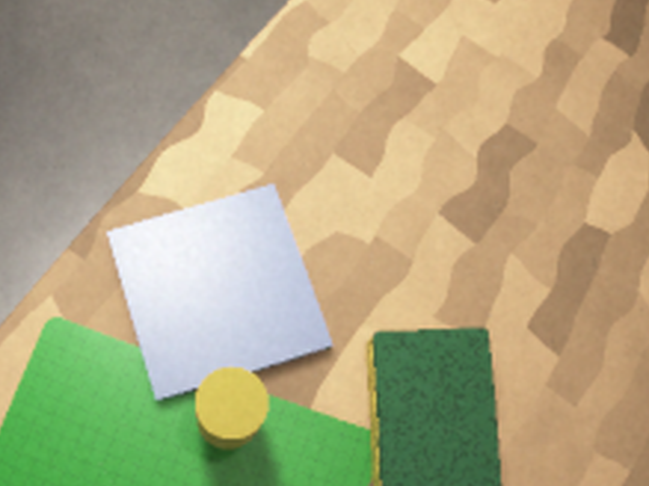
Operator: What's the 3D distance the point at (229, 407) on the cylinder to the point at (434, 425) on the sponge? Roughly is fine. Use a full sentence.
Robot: A straight line from the point at (229, 407) on the cylinder to the point at (434, 425) on the sponge would be 13 cm long.
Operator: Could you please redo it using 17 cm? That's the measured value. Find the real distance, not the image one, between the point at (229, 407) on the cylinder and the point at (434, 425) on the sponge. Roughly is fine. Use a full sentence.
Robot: From the point at (229, 407) on the cylinder to the point at (434, 425) on the sponge it is 17 cm.
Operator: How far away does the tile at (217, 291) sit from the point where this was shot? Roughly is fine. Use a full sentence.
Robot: The distance between the lens and the tile at (217, 291) is 62 cm.
